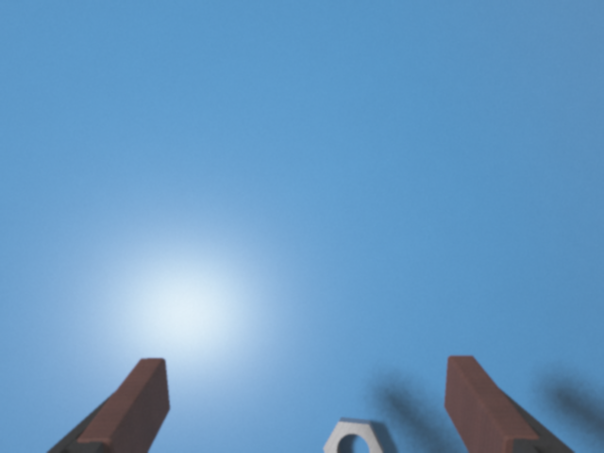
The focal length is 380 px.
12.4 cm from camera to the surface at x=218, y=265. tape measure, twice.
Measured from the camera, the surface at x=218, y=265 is 12.4 cm away.
